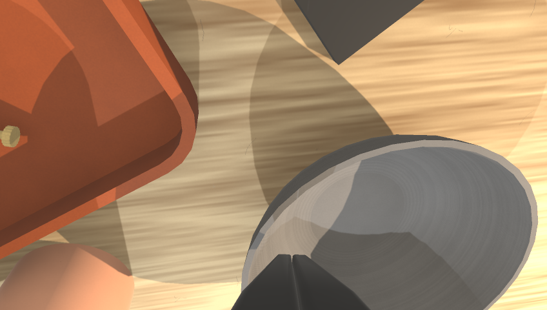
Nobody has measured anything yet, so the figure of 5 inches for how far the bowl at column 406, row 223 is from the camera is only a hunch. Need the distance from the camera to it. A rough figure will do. 9 inches
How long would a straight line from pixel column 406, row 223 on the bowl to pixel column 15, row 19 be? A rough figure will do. 9 inches
